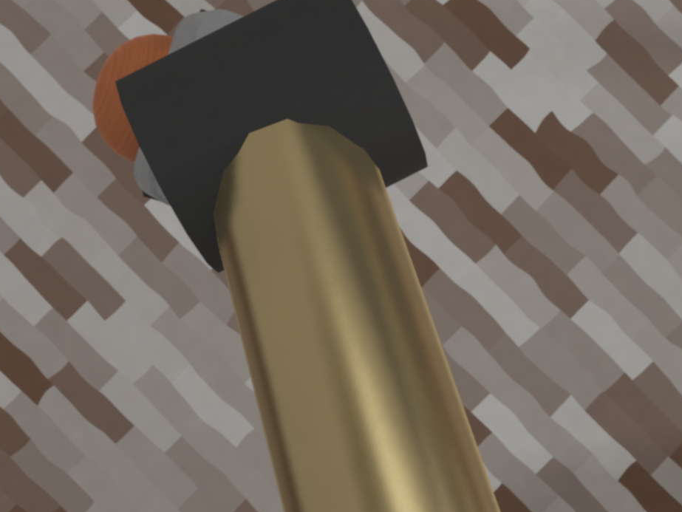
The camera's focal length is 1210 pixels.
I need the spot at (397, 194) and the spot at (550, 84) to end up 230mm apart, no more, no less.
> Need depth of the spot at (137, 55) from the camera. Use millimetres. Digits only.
625
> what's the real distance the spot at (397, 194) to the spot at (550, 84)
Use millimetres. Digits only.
135
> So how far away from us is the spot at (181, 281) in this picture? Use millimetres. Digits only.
861
